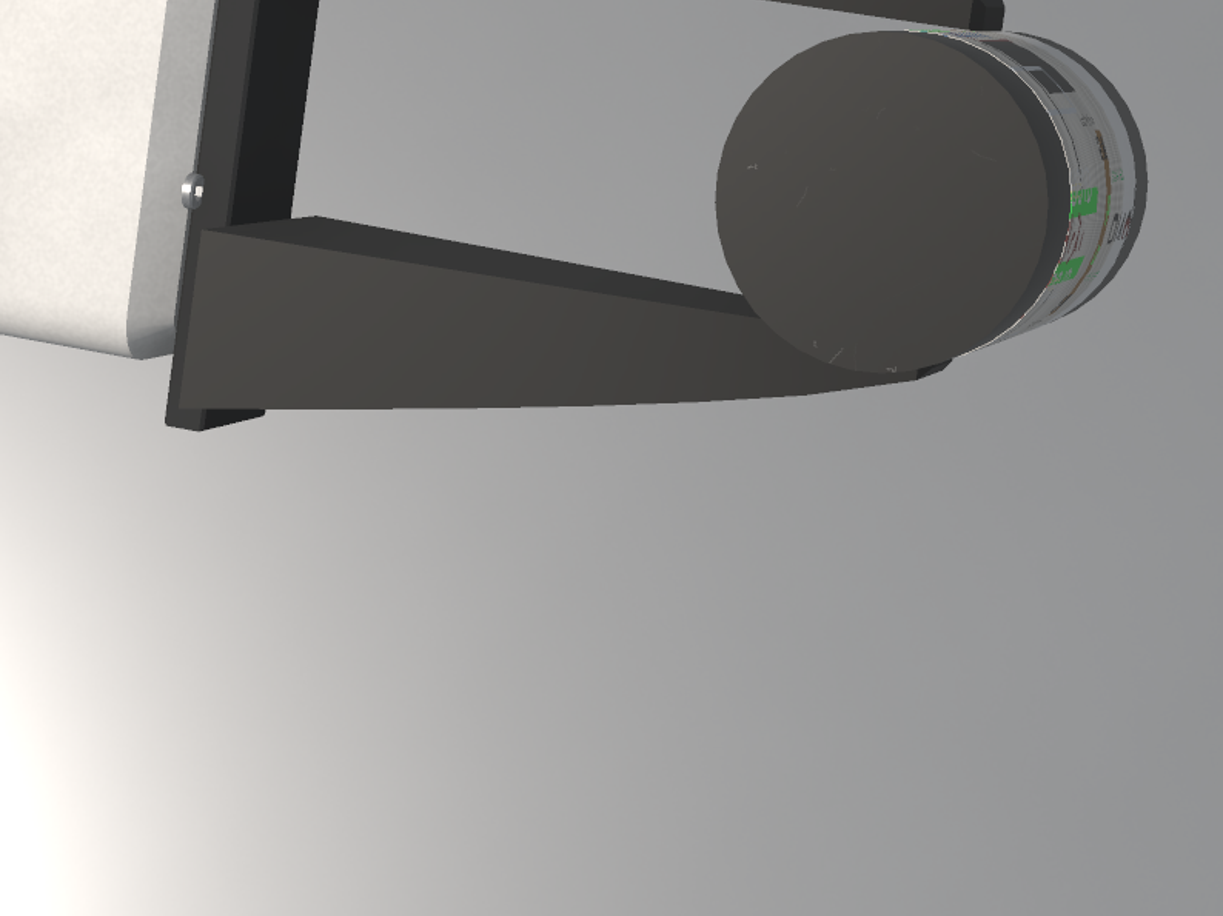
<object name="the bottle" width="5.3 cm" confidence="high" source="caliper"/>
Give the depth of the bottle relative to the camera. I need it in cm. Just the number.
64.3
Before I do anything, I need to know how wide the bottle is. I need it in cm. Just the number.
5.3
